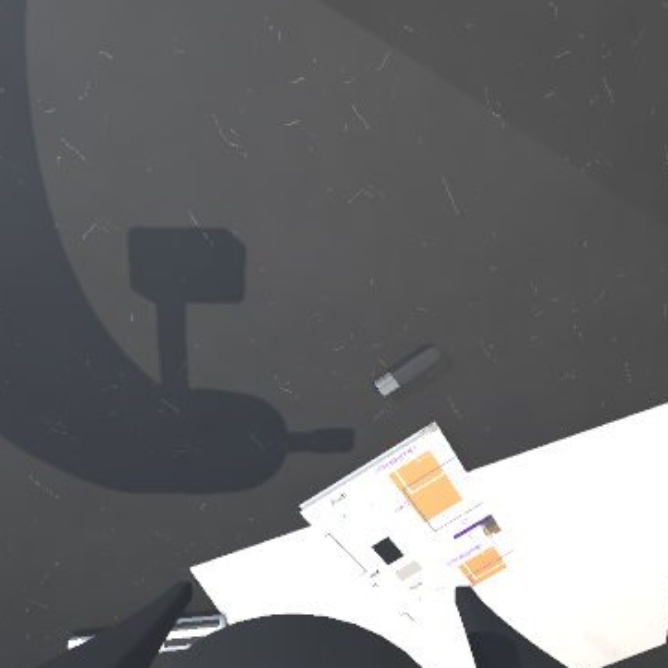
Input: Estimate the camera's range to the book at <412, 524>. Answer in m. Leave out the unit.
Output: 0.362
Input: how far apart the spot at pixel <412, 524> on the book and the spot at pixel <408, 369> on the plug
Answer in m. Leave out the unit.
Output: 0.158
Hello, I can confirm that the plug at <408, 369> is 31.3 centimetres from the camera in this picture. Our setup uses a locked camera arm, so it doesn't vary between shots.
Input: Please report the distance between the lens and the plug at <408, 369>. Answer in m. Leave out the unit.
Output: 0.313
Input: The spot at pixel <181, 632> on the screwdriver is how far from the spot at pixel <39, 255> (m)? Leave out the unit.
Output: 0.325
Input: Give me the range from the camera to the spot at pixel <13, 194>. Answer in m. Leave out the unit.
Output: 0.265
